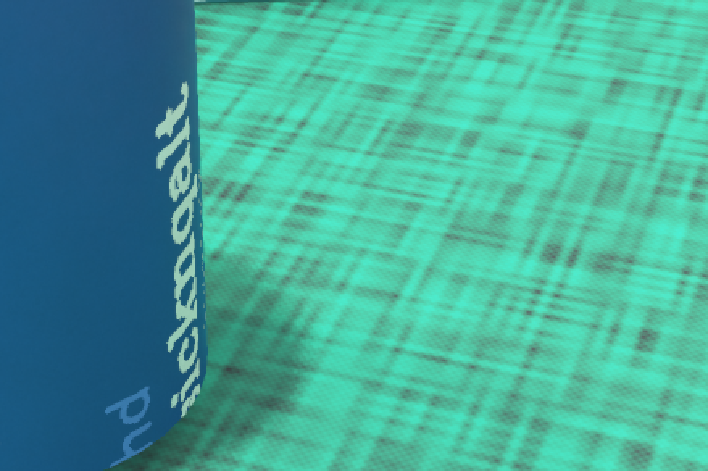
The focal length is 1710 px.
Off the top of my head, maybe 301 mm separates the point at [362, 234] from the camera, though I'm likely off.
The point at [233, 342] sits 298 mm from the camera.
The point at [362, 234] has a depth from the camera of 327 mm.
